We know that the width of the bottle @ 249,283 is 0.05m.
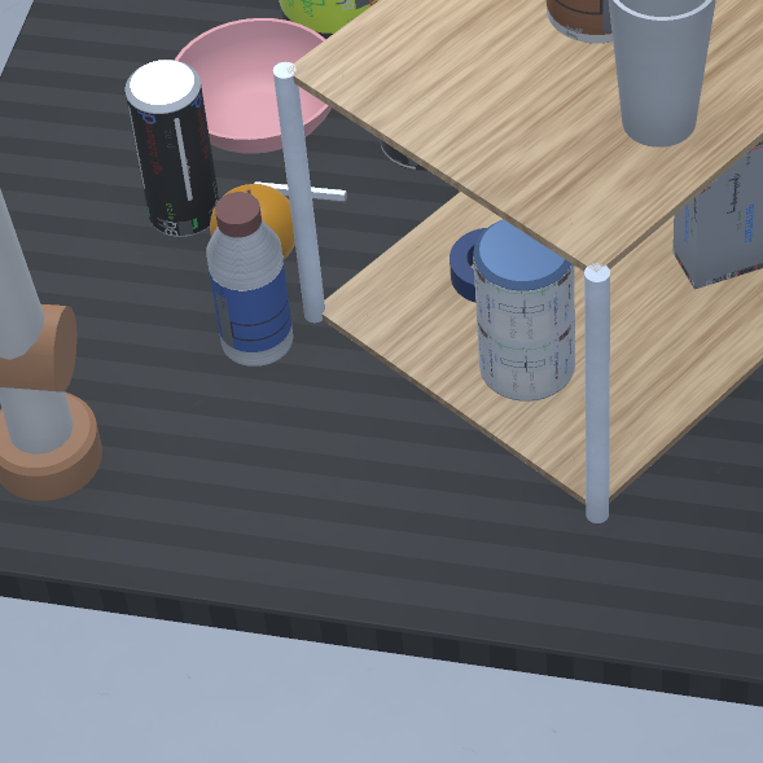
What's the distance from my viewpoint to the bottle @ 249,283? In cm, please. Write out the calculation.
True size ≈ 5.0 cm (your figure)
Edges: (211, 284), (284, 273)
Size in pixels = √((284 - 211)² + (284 - 273)²) = 74 px
Focal length ≈ 2650 px
Distance = focal length · true size / size in pixels = 2650 · 5.0 / 74 = 179.1 cm
